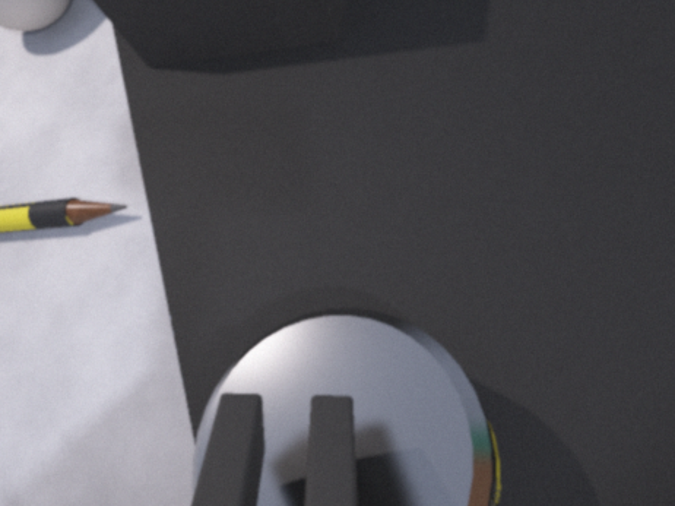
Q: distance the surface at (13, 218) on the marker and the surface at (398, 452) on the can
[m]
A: 0.224 m
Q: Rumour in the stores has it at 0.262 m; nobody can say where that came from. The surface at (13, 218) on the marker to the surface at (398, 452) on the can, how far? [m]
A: 0.224 m
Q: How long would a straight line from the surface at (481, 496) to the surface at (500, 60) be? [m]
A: 0.17 m
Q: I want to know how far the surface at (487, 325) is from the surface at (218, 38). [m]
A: 0.191 m
